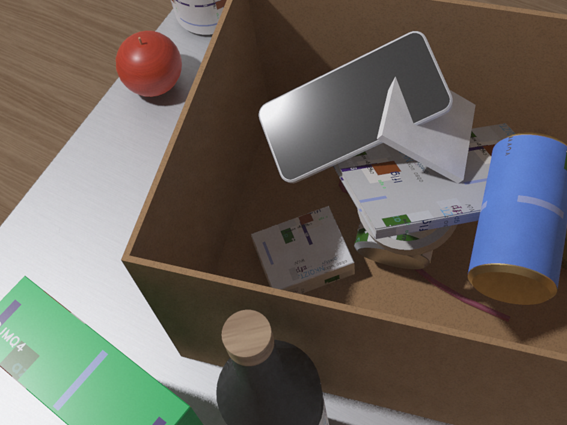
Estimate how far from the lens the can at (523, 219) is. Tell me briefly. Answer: 62cm, roughly.
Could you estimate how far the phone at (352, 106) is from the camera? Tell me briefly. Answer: Looks like 71.5cm.
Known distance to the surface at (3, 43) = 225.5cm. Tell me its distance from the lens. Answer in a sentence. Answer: You said it's 225.5cm.
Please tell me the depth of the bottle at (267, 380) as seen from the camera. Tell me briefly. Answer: Depth: 54cm.
